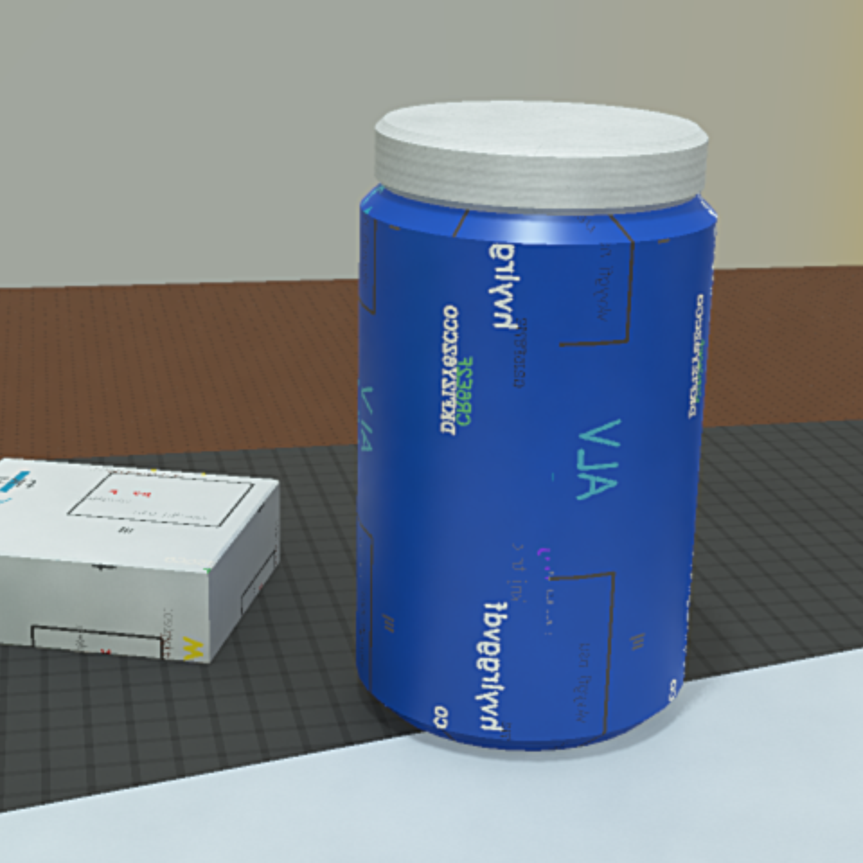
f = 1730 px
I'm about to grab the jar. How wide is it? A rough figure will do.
~8 cm
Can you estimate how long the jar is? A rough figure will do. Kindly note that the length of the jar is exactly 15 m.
I think there's been a mix-up: it looks like 15 cm, not 15 m.
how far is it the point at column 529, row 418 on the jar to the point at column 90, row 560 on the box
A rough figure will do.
~14 cm
